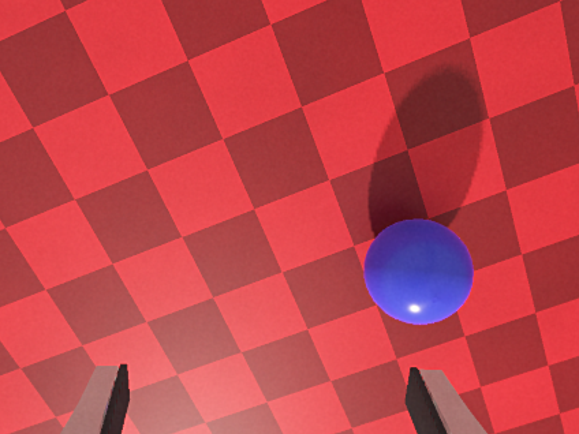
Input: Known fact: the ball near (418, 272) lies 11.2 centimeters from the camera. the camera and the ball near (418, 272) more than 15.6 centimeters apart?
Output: no
